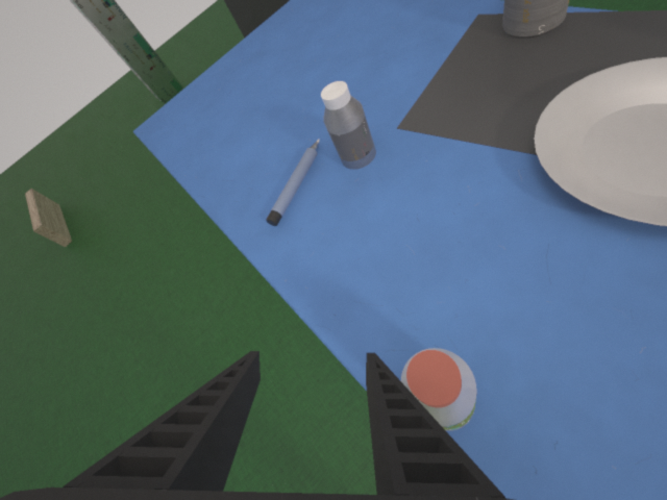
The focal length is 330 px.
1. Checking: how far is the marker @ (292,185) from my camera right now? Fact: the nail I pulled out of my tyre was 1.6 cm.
Estimated at 43 cm.
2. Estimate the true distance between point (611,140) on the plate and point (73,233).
Looks like 293.4 cm.
